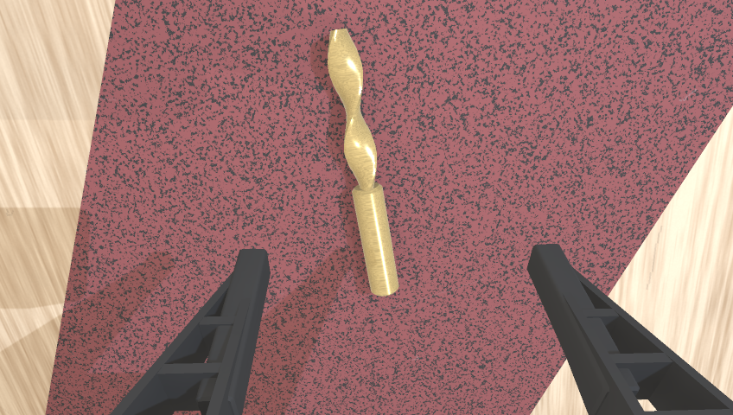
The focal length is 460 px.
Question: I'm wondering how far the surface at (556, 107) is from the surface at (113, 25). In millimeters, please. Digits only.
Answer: 152

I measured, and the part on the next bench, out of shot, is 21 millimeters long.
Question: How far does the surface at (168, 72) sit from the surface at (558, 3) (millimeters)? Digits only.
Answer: 131

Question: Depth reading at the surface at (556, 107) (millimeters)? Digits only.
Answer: 159

